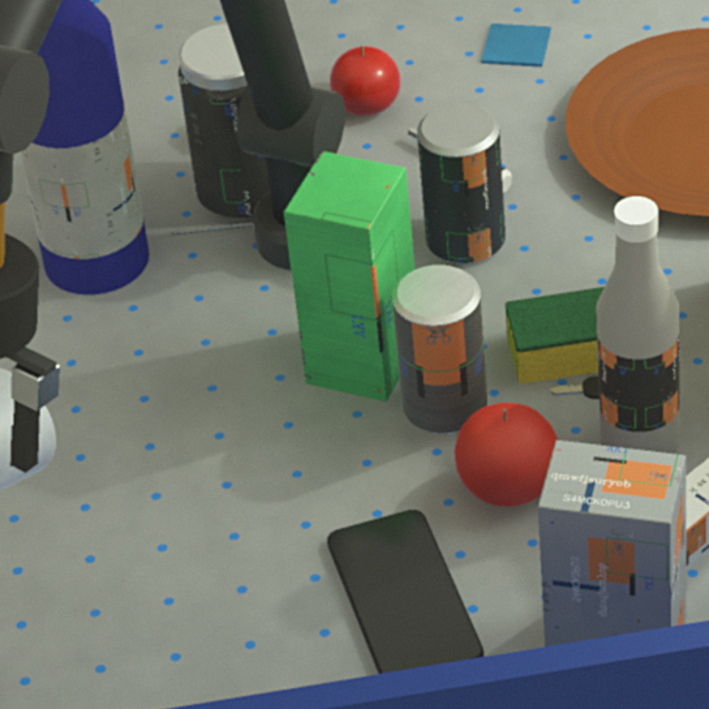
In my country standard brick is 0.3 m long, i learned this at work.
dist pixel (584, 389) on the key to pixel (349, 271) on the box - 0.2 m
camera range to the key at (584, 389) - 2.2 m
